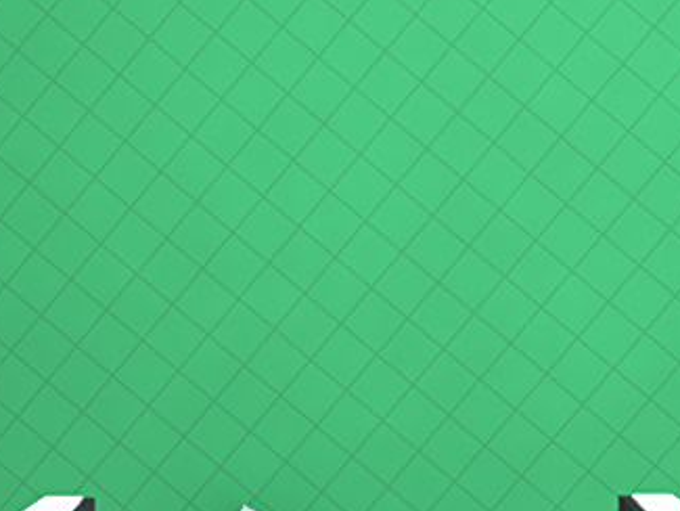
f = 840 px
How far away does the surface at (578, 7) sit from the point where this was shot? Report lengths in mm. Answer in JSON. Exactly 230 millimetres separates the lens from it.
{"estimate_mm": 230}
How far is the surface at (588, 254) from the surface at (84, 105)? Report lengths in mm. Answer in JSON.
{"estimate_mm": 146}
